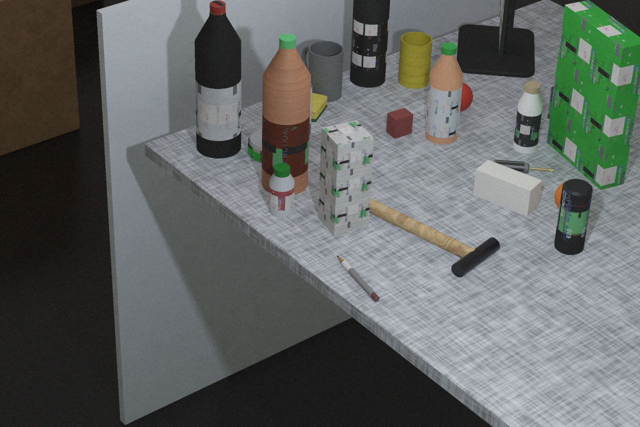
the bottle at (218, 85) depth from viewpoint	9 ft.
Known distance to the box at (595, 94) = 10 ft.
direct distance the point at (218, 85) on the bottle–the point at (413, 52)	2 ft.
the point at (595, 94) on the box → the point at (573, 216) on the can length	1 ft.
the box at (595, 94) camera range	10 ft.
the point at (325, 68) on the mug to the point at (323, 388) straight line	3 ft.
